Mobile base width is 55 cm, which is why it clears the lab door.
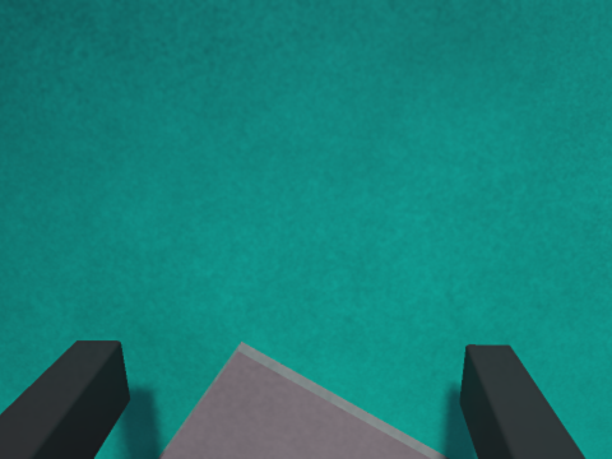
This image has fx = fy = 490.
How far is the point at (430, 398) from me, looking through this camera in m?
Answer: about 0.123 metres
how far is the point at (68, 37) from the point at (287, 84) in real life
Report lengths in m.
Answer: about 0.044 metres
